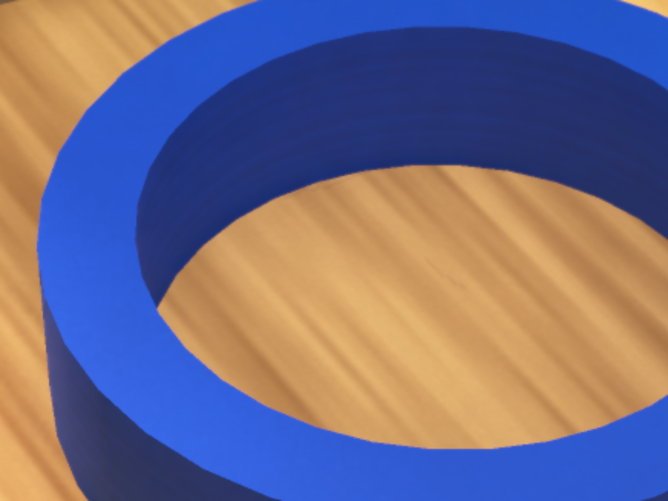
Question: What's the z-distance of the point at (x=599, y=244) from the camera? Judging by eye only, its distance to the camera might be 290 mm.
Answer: 389 mm

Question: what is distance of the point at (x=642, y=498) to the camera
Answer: 324 mm

